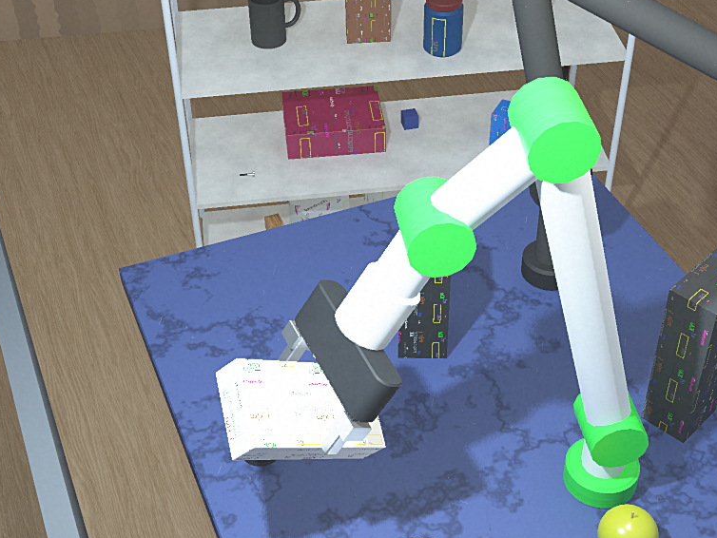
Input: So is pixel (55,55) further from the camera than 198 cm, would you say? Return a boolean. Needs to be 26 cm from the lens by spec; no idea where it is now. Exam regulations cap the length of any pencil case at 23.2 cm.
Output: true
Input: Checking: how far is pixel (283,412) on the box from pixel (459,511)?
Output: around 28.9 cm
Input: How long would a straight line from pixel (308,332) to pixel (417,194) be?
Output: around 20 cm
